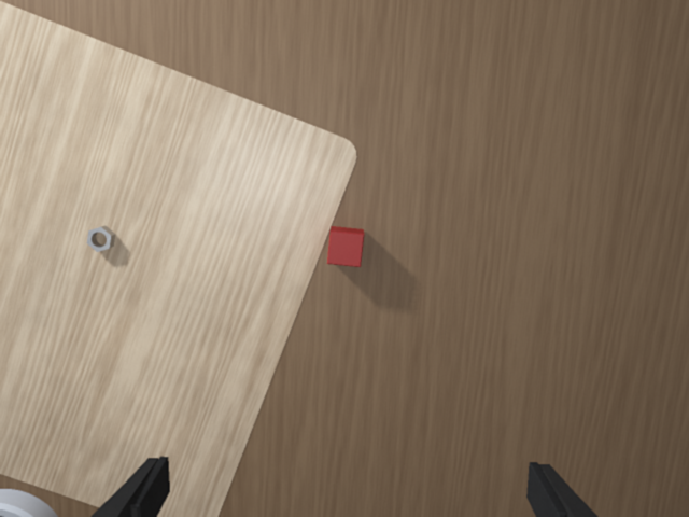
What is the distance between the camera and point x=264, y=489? 458 millimetres
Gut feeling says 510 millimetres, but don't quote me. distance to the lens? 458 millimetres
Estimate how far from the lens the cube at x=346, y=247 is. 397 millimetres
